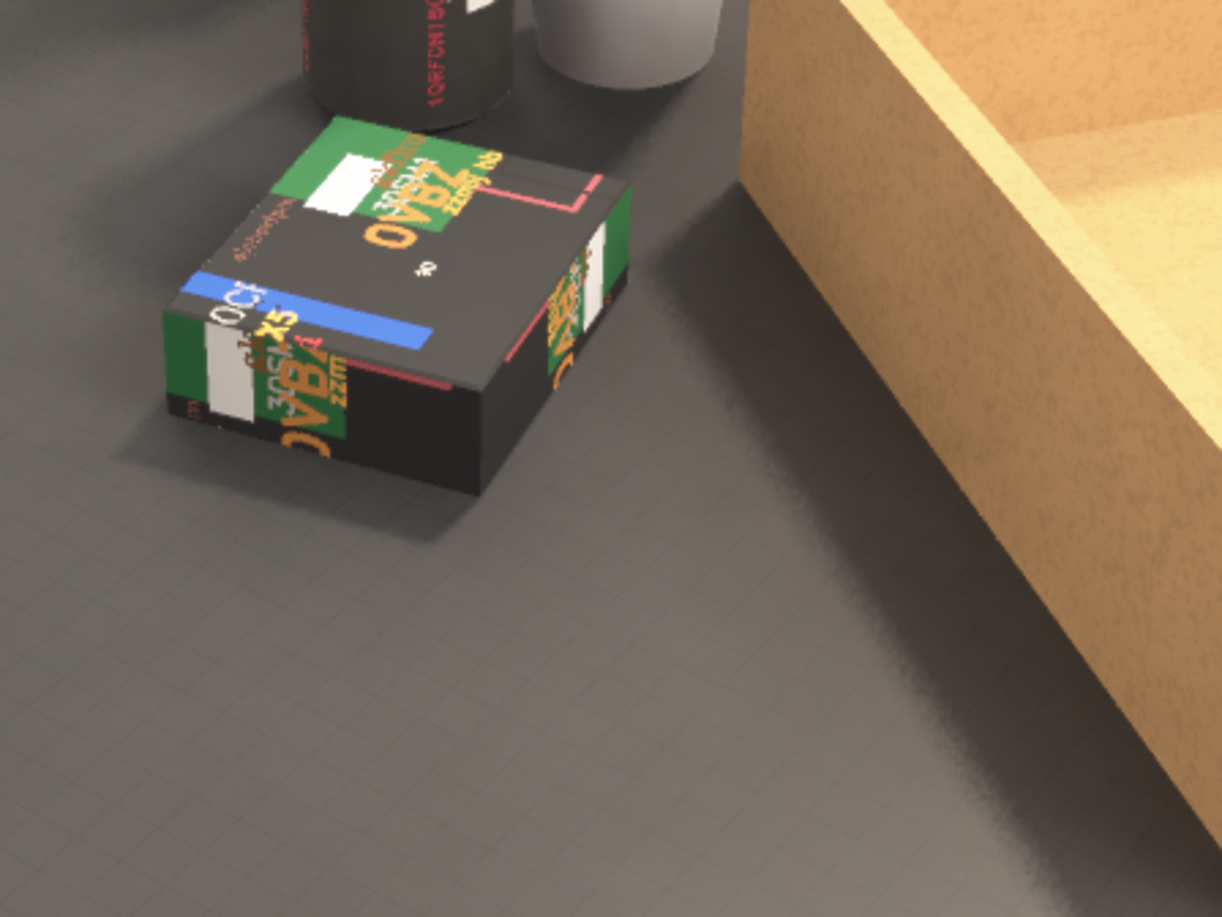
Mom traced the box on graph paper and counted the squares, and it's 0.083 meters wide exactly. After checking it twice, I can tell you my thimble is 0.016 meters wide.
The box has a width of 0.083 meters.
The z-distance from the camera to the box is 0.662 meters.
